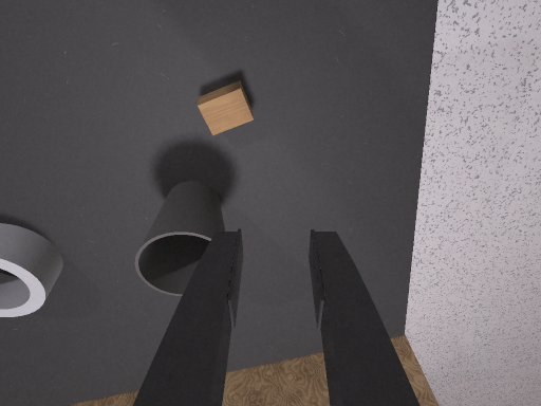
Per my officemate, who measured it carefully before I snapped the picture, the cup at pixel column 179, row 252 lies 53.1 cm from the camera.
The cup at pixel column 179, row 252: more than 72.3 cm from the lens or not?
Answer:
Nope.
